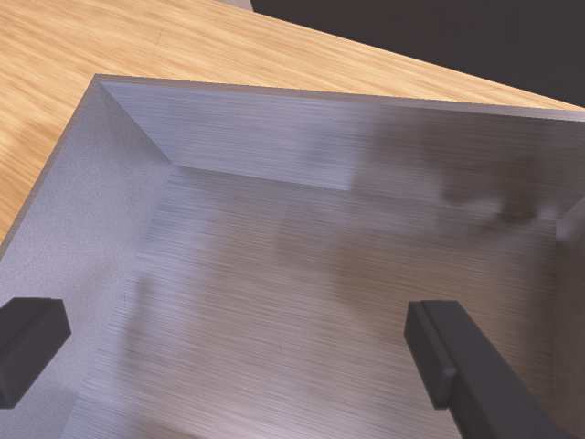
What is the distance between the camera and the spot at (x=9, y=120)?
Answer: Looks like 32.4 cm.
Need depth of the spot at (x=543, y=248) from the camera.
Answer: I'd estimate 20.1 cm.
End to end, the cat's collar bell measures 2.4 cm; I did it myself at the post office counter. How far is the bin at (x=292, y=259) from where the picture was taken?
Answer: Around 22.5 cm.
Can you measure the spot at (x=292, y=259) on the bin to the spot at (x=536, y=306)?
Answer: It comes to 12.8 cm.
